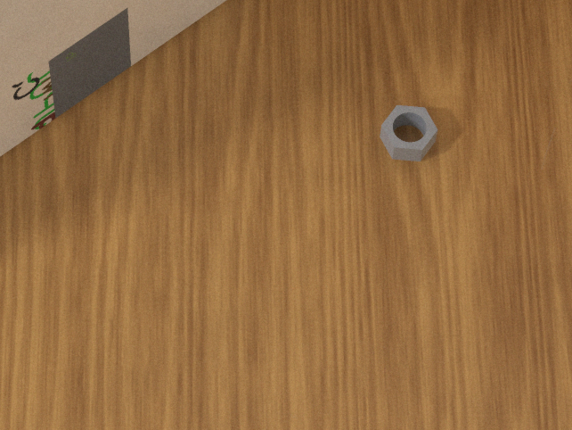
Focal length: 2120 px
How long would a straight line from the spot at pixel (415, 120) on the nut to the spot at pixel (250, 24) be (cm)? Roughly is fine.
approximately 5 cm
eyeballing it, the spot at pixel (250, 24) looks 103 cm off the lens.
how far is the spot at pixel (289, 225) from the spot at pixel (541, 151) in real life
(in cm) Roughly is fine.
approximately 7 cm
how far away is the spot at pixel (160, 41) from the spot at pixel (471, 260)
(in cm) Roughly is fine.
approximately 10 cm
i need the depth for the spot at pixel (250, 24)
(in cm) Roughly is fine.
approximately 58 cm
